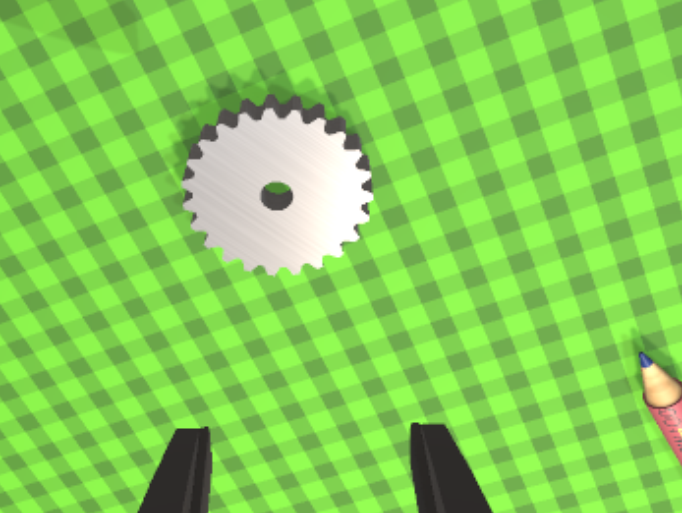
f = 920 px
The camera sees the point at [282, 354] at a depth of 10 inches.
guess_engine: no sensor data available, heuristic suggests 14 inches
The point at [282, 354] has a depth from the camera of 10 inches.
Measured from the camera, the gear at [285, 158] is 8 inches away.
